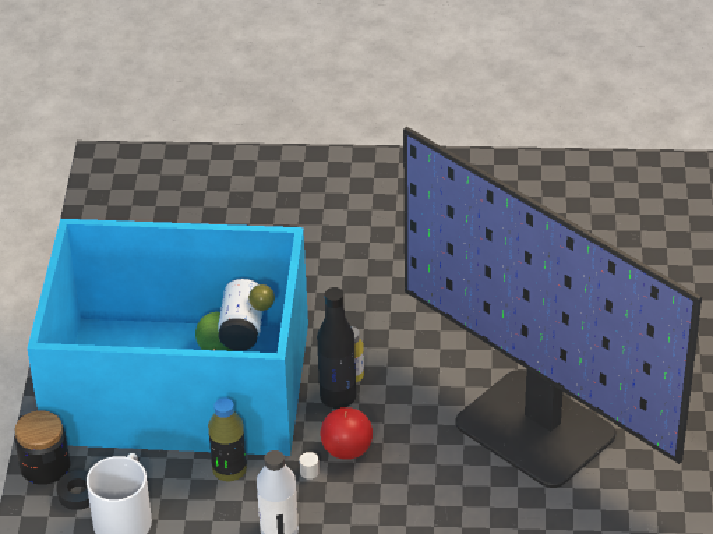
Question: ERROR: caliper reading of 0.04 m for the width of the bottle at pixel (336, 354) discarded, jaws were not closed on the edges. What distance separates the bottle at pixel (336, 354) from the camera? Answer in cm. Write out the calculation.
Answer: True size ≈ 5.5 cm
Endpoints: (318, 348), (353, 347)
Apparent size = √((353 - 318)² + (348 - 347)²) = 35 px
Focal length ≈ 2280 px
Depth = focal length × true size / apparent size = 2280 × 5.5 / 35 = 358.3 cm
